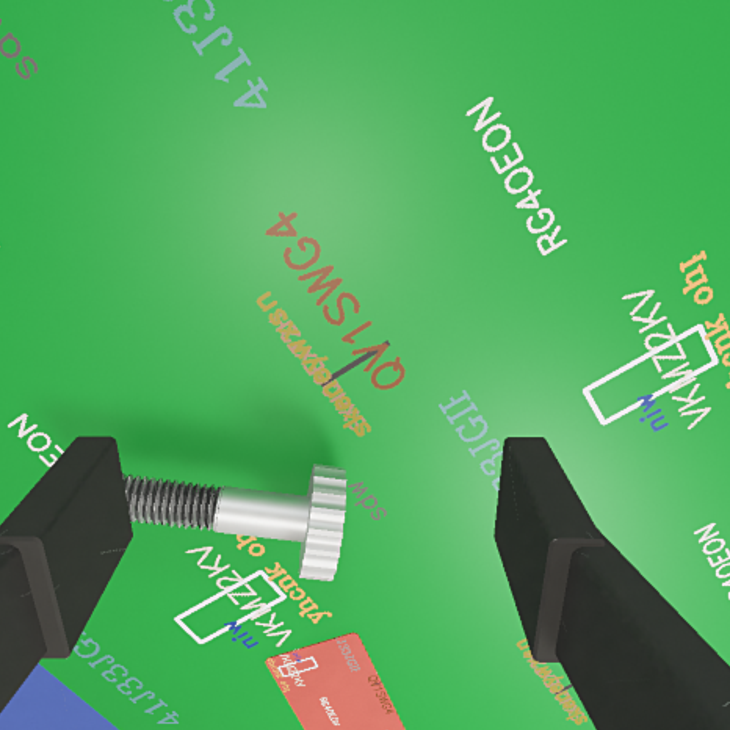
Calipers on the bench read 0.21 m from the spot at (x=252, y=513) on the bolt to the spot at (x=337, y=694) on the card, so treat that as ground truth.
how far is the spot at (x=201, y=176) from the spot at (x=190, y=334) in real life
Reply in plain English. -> Straight line: 0.089 m.
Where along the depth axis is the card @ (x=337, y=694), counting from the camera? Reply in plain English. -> 0.451 m.
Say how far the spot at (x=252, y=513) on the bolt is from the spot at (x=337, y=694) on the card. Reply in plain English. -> Straight line: 0.21 m.
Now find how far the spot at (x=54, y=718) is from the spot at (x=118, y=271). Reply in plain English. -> Straight line: 2.179 m.
